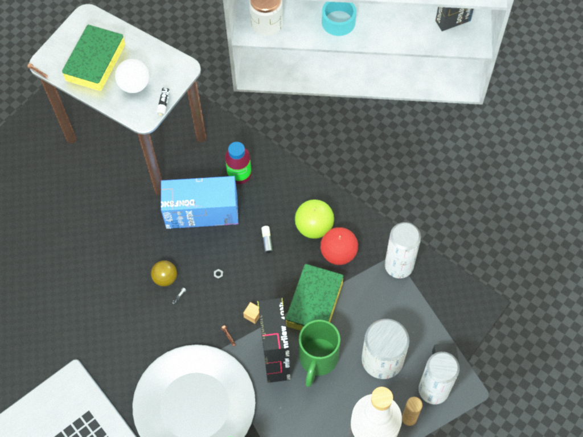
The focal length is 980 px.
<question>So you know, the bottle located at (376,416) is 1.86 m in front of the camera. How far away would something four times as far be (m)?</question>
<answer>7.44 m</answer>
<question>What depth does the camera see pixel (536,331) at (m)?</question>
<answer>3.24 m</answer>
